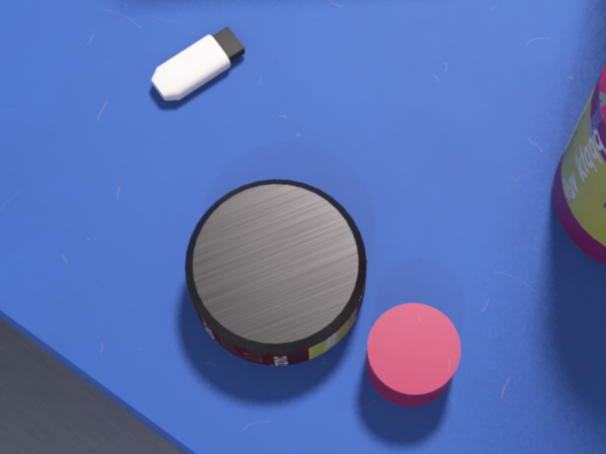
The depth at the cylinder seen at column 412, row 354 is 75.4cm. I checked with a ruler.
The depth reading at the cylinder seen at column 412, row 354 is 75.4cm.
